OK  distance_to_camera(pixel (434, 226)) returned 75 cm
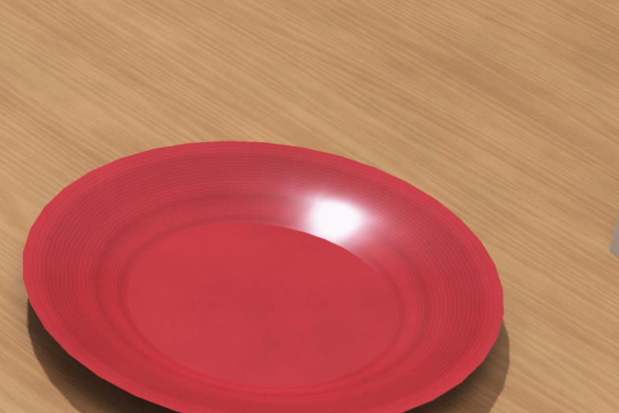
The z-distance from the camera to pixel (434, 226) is 75 cm.
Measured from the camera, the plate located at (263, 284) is 72.6 cm away.
